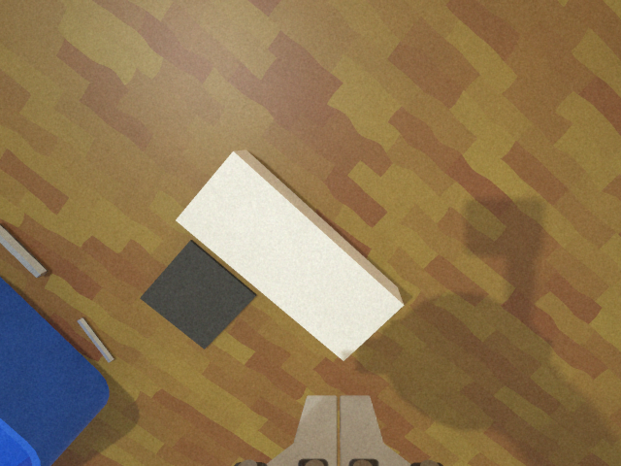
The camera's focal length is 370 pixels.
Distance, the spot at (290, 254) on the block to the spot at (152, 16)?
approx. 13.1 cm
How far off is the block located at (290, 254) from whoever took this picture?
approx. 17.9 cm
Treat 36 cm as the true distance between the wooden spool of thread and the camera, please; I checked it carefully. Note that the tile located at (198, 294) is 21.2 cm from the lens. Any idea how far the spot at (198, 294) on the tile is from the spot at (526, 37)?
approx. 21.3 cm
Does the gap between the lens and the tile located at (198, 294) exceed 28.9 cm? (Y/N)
N
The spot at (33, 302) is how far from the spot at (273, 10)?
approx. 21 cm
